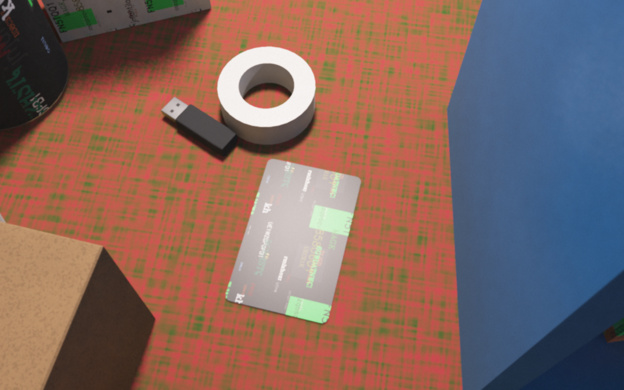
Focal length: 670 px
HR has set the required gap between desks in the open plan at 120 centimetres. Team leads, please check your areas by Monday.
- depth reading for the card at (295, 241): 35.5 centimetres
